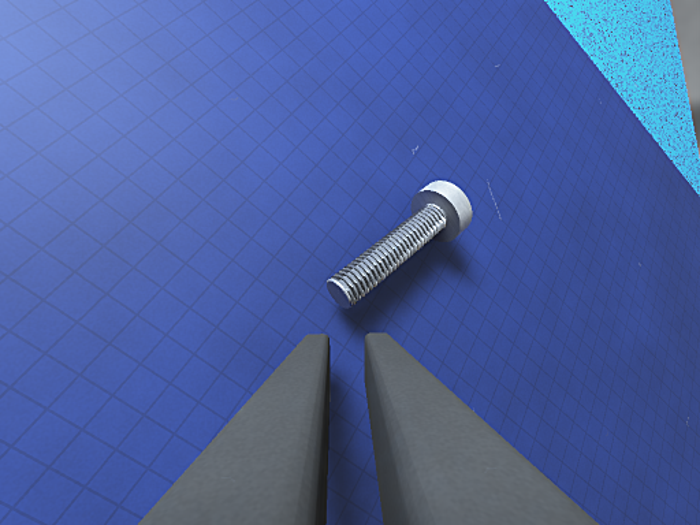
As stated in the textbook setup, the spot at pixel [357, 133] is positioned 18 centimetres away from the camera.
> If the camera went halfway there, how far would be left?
9 centimetres
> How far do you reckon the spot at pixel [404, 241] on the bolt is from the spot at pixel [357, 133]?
6.7 centimetres
